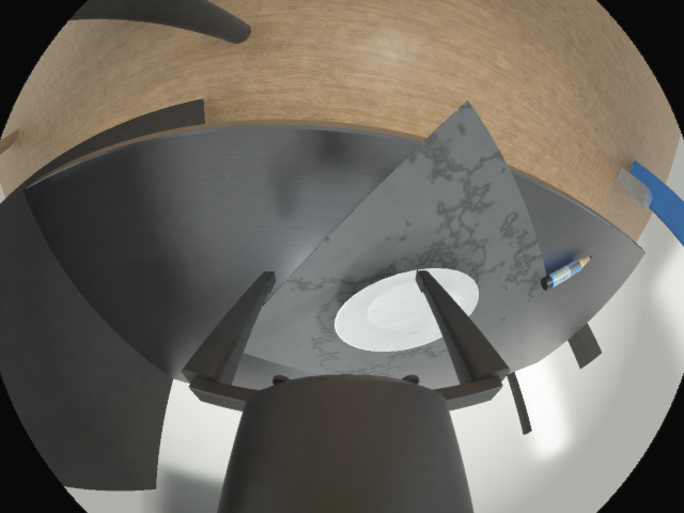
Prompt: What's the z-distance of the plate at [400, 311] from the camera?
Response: around 23.3 cm

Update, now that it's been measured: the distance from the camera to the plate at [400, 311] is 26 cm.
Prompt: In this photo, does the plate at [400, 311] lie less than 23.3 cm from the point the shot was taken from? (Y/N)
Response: N

